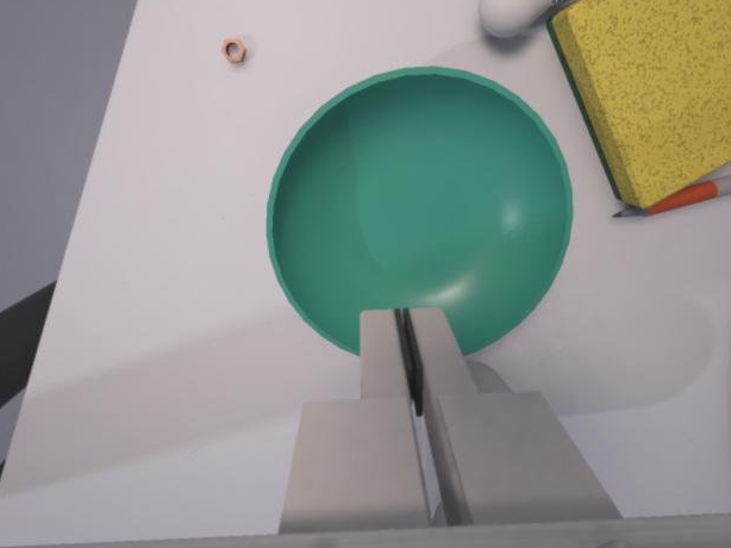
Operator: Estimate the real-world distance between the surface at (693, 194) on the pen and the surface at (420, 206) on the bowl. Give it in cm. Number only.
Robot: 14.9
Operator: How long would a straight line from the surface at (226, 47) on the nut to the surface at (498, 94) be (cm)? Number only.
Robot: 12.9
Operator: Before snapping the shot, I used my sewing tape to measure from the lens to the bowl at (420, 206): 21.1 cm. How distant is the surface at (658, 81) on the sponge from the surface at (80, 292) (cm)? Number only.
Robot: 30.6
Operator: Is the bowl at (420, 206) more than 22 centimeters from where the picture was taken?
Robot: no
